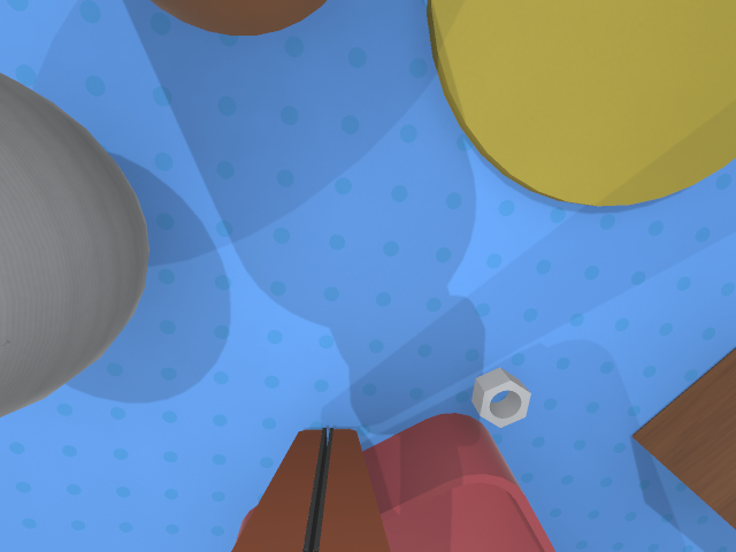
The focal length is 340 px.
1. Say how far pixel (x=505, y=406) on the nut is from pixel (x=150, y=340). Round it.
0.1 metres
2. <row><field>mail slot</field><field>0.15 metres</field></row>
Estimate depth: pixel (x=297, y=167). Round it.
0.08 metres
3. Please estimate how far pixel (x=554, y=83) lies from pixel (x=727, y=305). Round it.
0.08 metres
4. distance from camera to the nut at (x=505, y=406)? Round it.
0.1 metres
